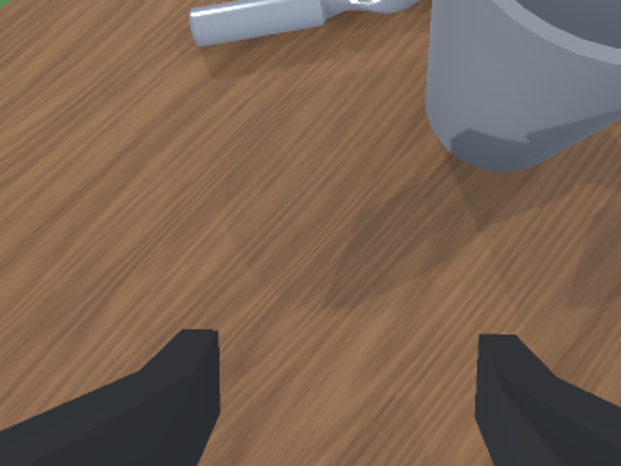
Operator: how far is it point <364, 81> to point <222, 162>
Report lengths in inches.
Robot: 2
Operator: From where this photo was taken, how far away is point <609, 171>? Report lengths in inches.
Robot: 6.5
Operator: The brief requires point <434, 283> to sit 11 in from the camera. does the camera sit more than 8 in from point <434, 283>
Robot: No.
